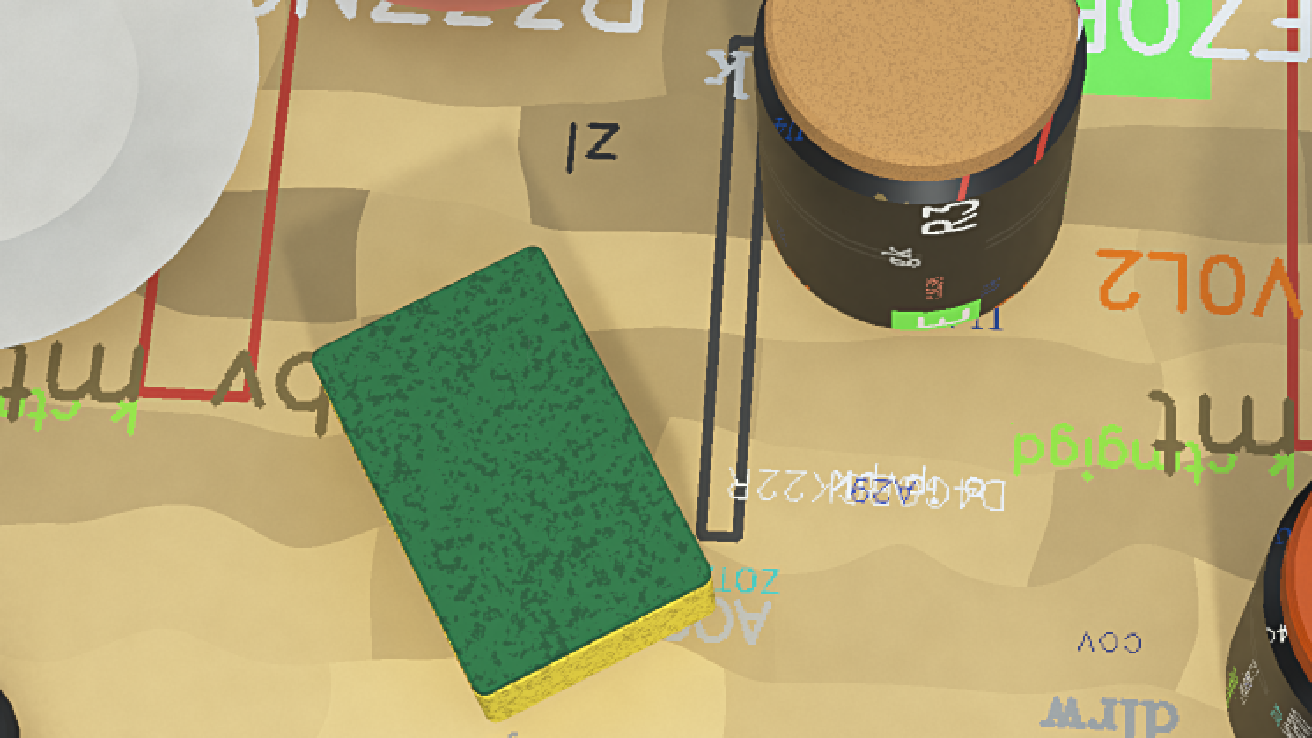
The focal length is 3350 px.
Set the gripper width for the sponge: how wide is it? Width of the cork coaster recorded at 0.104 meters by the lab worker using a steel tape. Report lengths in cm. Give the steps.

Distance ≈ 91.6 cm
Endpoints: (399, 540), (633, 422)
Size in pixels = √((633 − 399)² + (540 − 422)²) = 262 px
Real size = distance × size in pixels ÷ focal length = 91.6 × 262 ÷ 3350 = 7.2 cm
